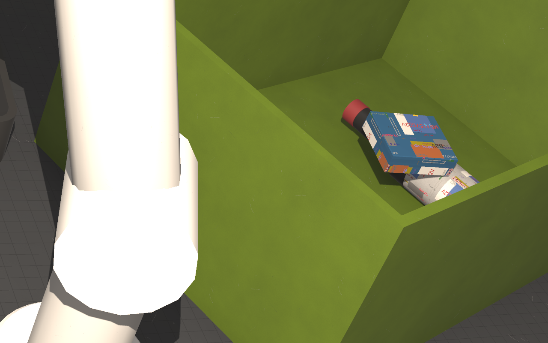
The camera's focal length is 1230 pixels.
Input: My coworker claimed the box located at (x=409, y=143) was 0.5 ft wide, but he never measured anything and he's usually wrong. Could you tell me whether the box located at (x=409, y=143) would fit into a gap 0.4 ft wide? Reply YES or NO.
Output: YES
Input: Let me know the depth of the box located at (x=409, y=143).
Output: About 4.4 ft from the camera.
